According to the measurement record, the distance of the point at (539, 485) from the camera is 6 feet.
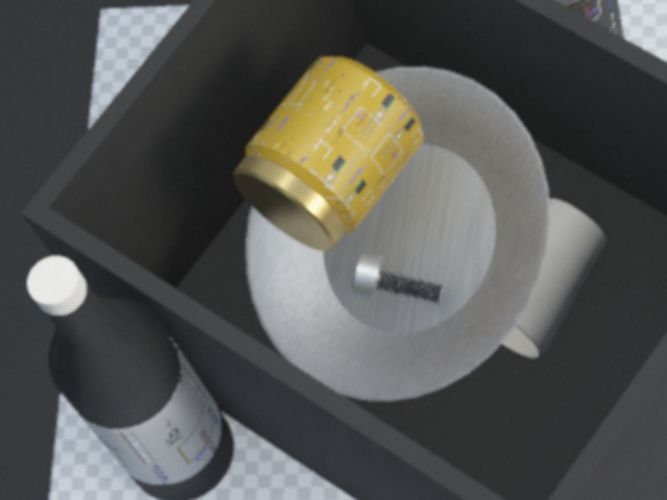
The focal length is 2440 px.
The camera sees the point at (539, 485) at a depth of 6 feet.
